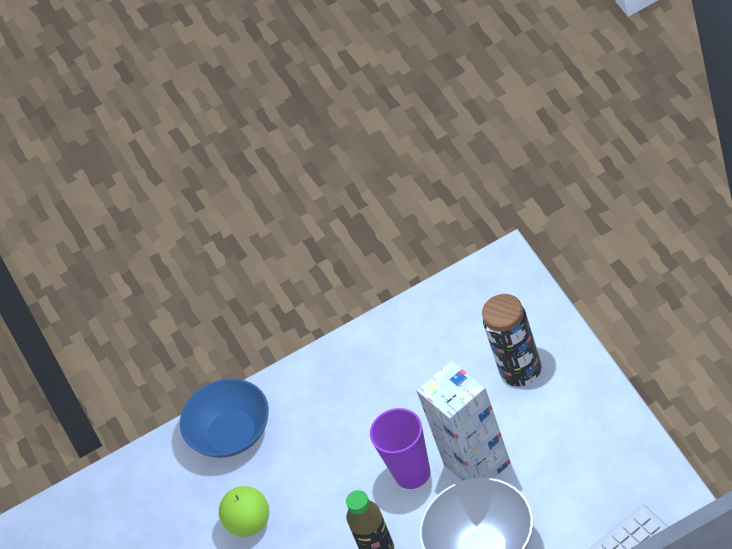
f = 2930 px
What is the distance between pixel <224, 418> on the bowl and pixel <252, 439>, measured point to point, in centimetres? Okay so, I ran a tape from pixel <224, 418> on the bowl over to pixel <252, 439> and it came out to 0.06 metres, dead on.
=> 6
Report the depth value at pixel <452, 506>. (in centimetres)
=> 370
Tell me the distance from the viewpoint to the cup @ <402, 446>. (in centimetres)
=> 377
